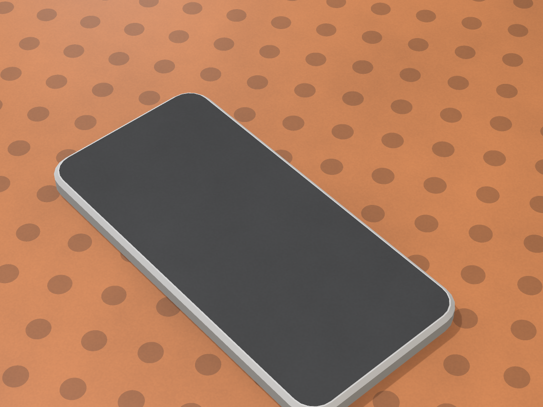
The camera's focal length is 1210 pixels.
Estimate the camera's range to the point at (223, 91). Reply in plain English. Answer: I'd estimate 47.9 centimetres.
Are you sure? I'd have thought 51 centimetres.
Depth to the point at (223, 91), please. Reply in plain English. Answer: It's about 47.9 centimetres away.
